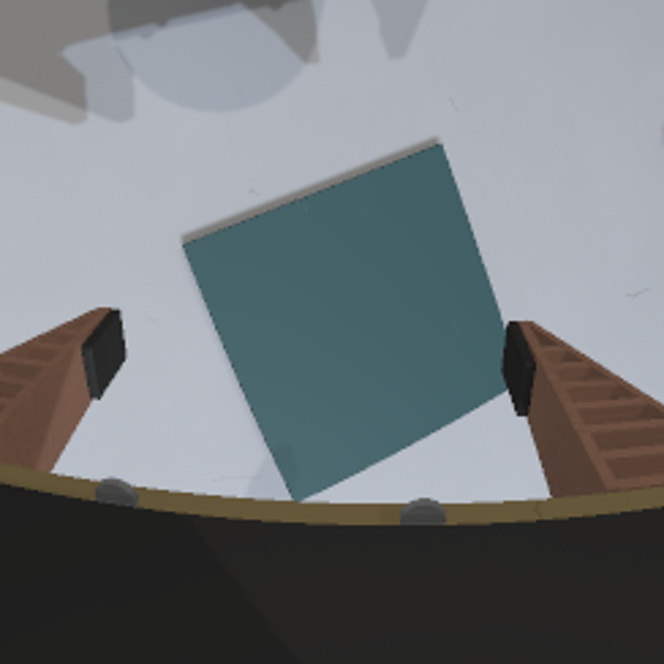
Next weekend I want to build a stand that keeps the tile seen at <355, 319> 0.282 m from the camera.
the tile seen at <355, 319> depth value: 0.221 m
